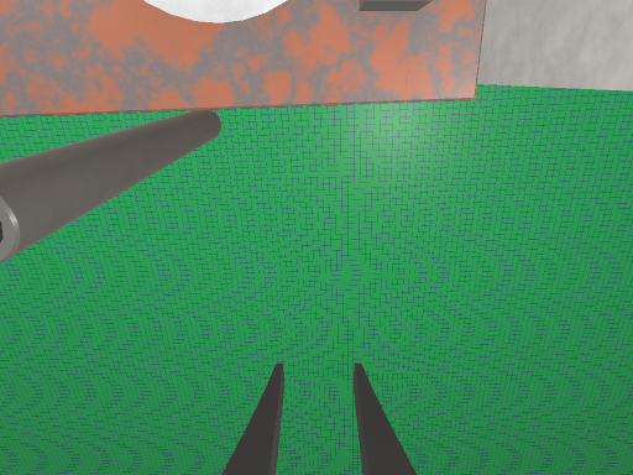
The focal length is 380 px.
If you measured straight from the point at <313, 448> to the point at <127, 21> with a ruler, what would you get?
67.3 inches
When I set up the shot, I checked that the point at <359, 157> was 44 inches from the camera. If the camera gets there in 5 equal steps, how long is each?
8.8 inches
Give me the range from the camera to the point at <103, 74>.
12.6 inches
